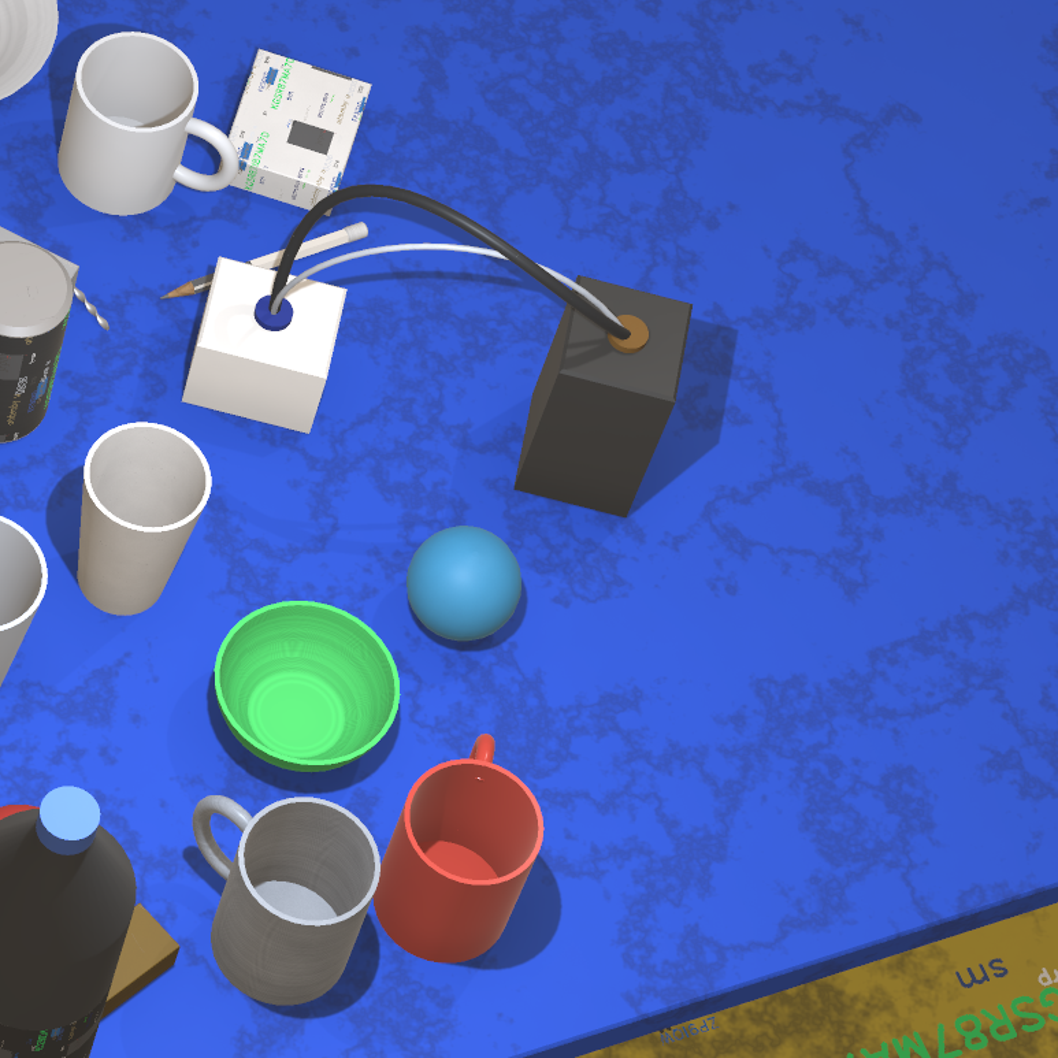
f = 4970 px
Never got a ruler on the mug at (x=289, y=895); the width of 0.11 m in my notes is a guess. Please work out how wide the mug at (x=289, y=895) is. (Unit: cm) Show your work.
Depth ≈ 272.1 cm
Endpoints: (221, 900), (371, 900)
Size in pixels = 371 − 221 = 150 px
True size = depth × size in pixels / focal length = 272.1 × 150 / 4970 = 8.2 cm
